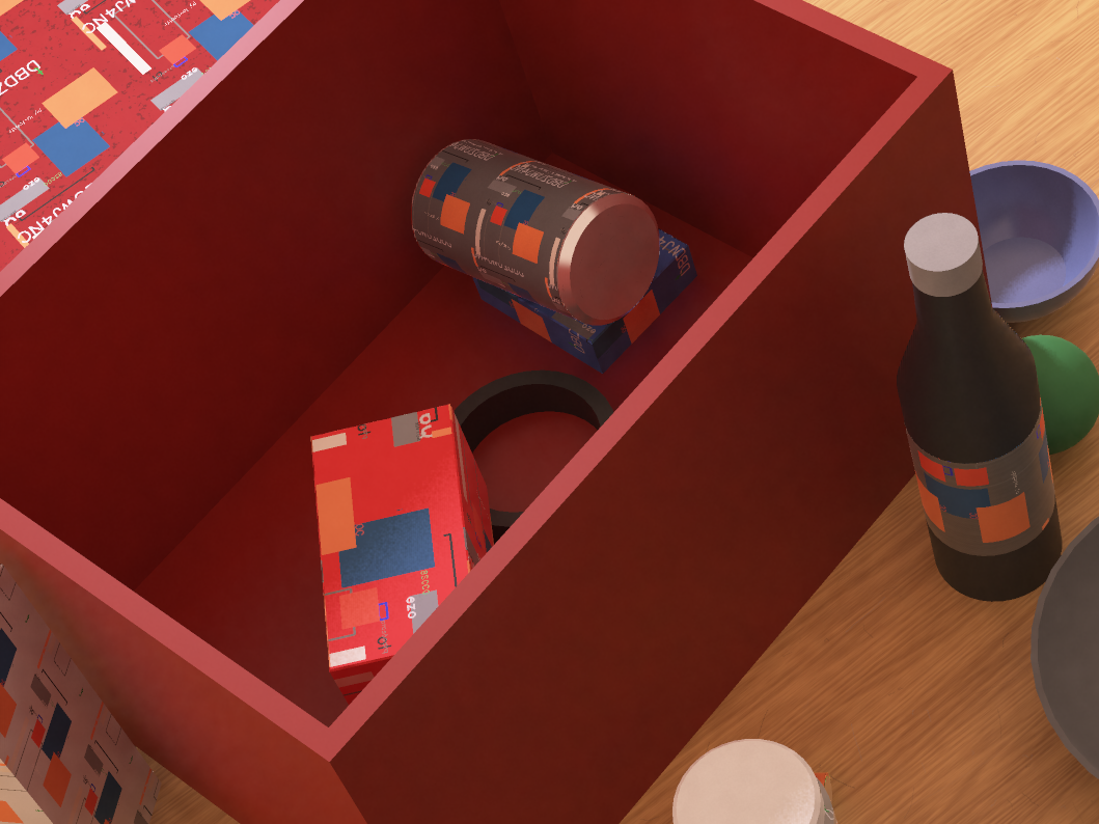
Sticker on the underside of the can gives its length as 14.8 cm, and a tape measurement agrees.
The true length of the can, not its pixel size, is 14.8 cm.
